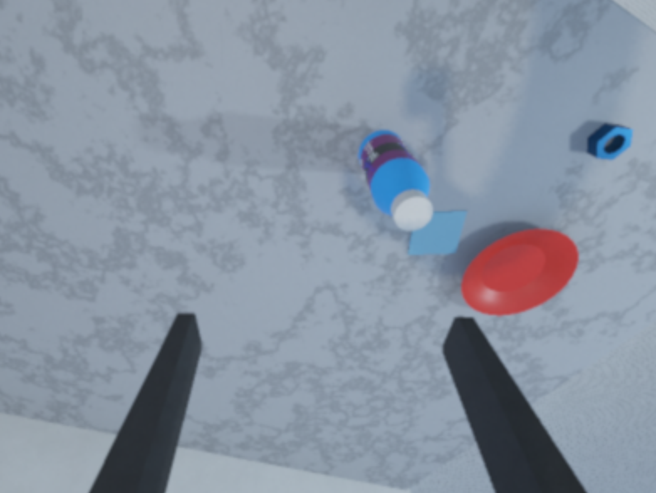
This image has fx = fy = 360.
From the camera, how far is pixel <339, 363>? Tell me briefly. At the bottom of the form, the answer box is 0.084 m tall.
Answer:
Maybe 0.605 m.
